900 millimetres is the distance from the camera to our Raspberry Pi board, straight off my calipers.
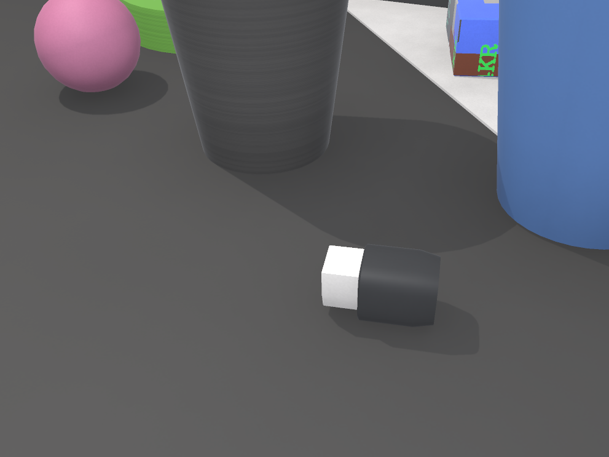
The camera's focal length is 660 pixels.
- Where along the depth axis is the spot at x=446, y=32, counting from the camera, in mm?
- 384 millimetres
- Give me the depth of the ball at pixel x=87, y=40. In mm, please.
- 300 millimetres
